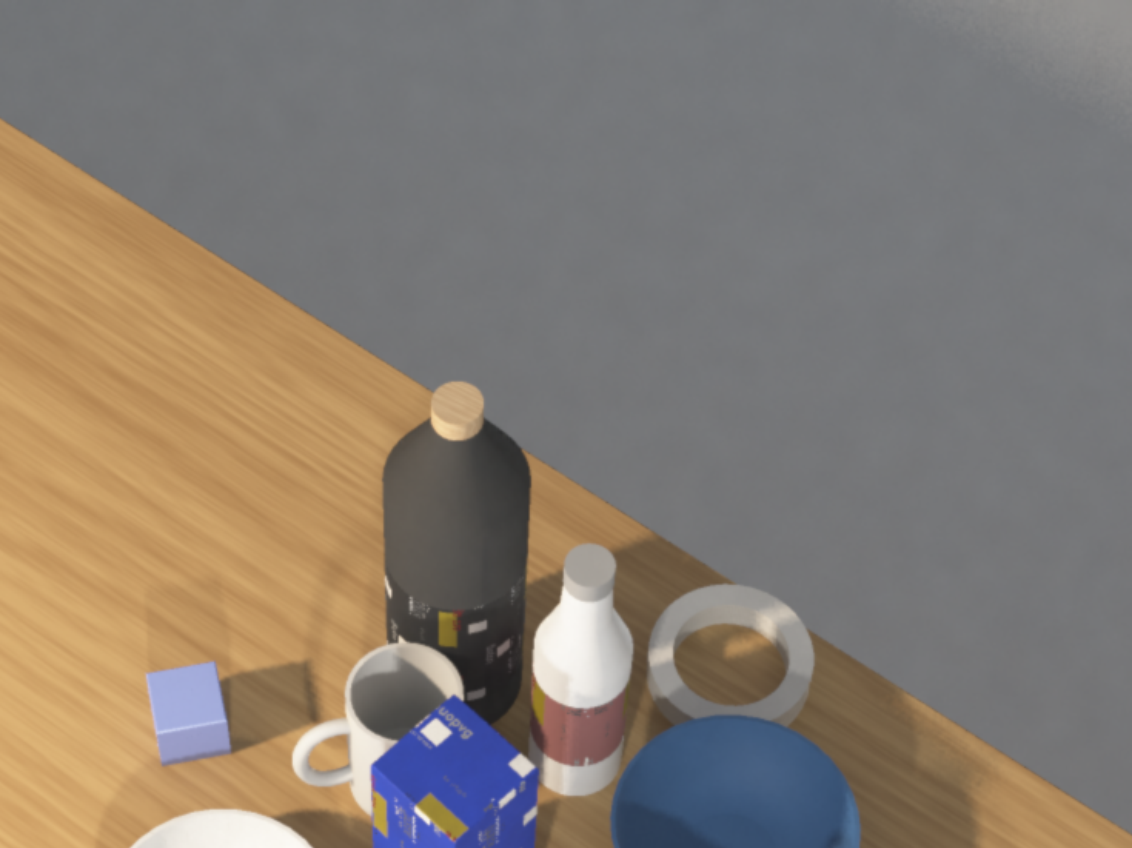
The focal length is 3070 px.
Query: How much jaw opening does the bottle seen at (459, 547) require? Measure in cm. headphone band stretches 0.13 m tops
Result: 9 cm
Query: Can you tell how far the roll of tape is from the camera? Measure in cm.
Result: 202 cm
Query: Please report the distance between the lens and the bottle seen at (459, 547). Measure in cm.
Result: 179 cm
